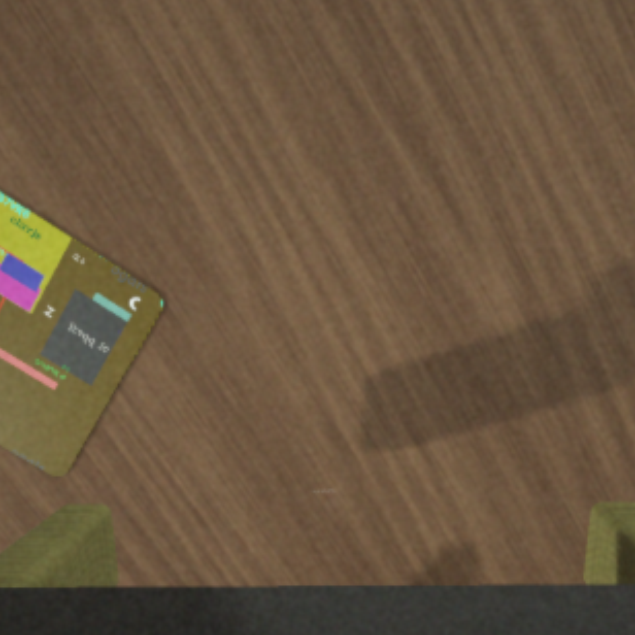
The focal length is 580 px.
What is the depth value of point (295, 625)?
Somewhere near 36 mm.
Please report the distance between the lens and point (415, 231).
139 mm or so.
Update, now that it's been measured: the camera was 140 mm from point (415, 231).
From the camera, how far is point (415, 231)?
140 mm, going by the figure you gave.
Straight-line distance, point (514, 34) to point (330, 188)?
It comes to 51 mm.
